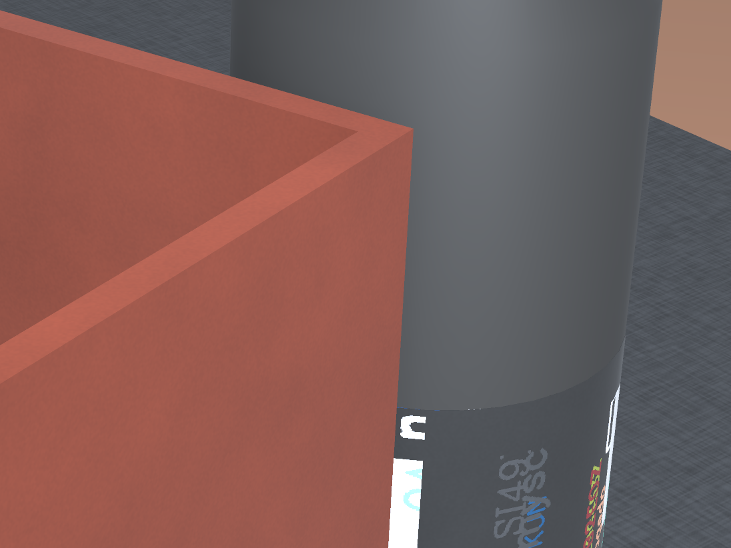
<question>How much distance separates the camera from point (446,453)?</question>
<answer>46 cm</answer>
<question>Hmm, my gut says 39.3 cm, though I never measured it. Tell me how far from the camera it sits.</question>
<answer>46 cm</answer>
